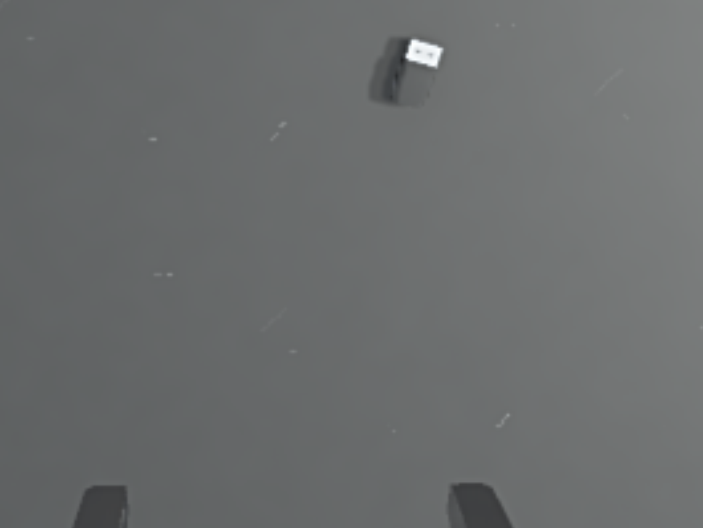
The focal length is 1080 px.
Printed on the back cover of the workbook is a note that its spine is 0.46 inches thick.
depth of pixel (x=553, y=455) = 22.5 inches
